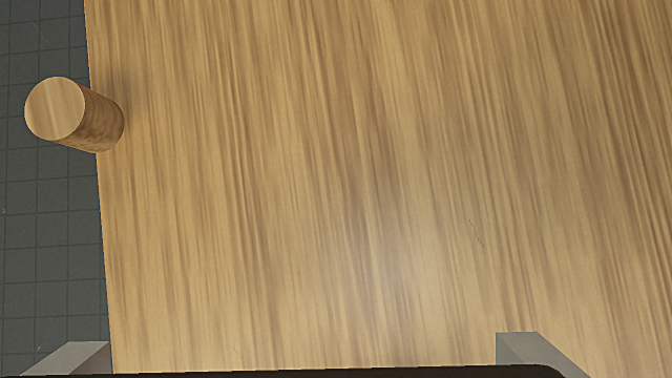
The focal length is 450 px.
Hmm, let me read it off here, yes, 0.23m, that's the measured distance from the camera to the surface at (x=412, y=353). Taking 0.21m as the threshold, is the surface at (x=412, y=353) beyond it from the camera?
Yes
